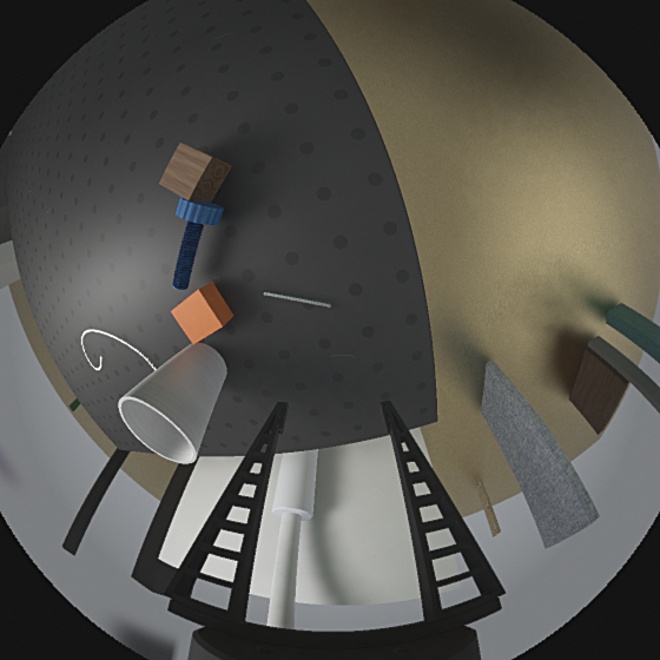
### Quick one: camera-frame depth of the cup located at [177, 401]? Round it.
15 centimeters

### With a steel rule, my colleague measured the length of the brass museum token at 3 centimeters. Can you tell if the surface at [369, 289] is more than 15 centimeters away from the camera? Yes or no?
yes

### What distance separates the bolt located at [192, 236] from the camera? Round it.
15 centimeters

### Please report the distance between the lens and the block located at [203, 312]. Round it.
18 centimeters

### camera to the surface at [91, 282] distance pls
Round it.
19 centimeters

